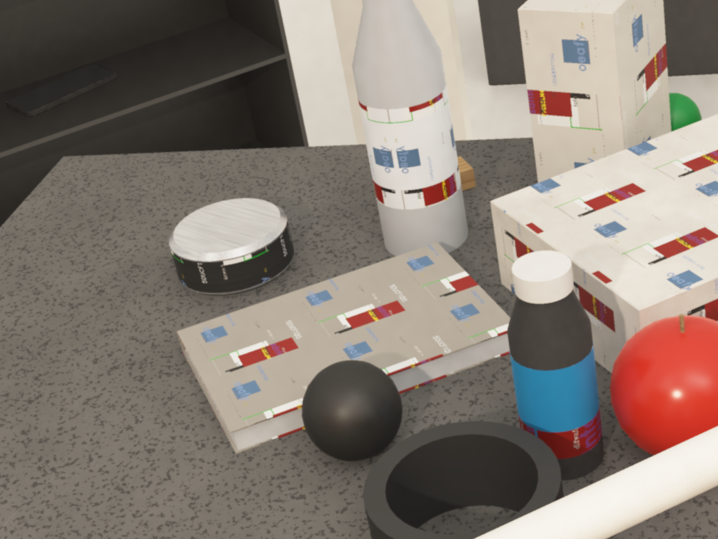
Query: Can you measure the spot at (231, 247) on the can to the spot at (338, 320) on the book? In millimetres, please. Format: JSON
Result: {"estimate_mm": 112}
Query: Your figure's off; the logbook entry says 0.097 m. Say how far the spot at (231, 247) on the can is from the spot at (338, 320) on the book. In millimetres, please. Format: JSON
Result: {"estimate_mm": 97}
